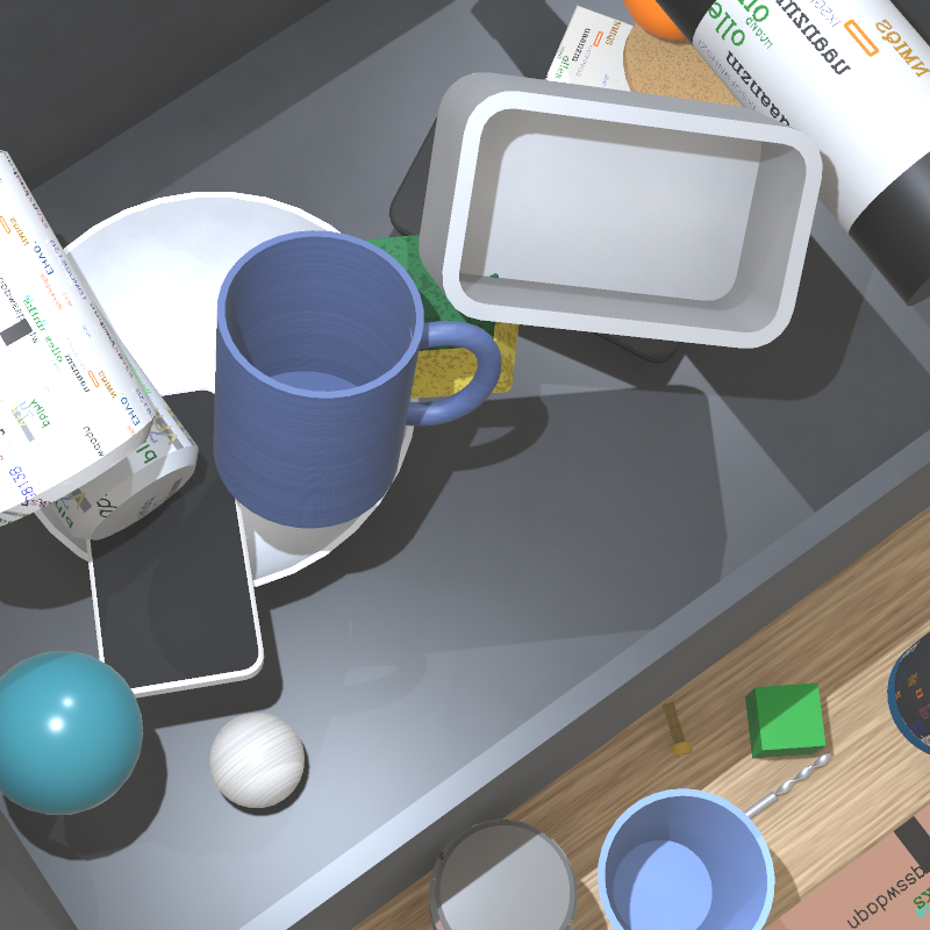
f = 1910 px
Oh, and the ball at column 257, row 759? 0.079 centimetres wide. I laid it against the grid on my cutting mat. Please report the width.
About 4.2 centimetres, going by the photo. Is 0.079 centimetres a typo?
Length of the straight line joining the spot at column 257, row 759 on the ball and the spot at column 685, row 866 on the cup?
approximately 20.1 centimetres
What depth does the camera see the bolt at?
approximately 88.5 centimetres
